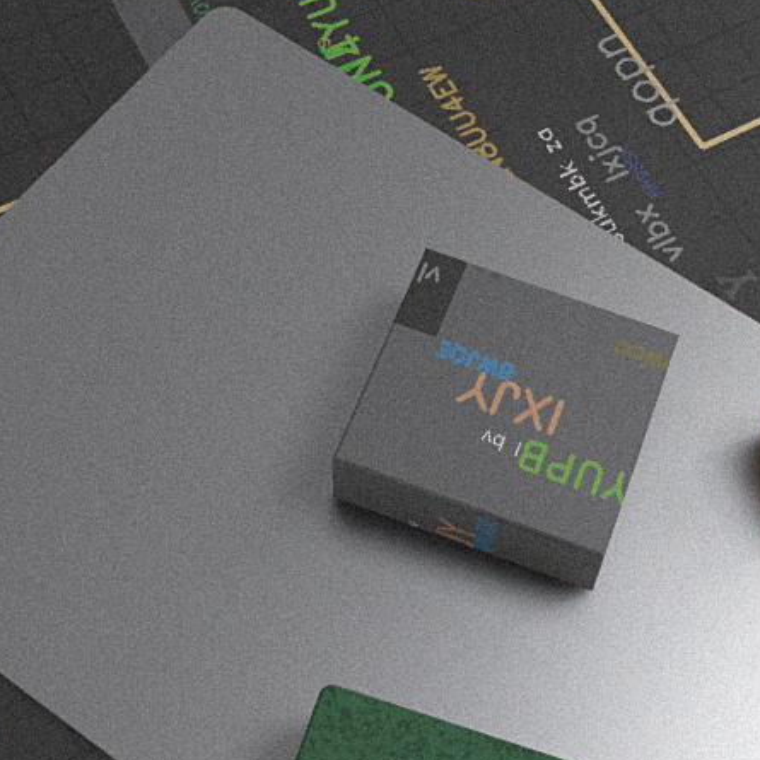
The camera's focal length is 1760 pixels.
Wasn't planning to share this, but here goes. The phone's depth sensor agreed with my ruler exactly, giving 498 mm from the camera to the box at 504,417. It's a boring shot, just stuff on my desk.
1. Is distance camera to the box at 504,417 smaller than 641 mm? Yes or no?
yes
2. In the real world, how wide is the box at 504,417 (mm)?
~79 mm
